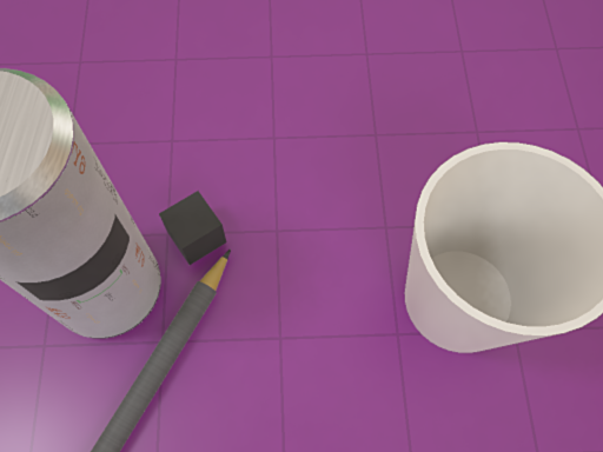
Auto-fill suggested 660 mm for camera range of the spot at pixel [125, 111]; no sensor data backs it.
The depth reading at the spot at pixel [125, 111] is 324 mm.
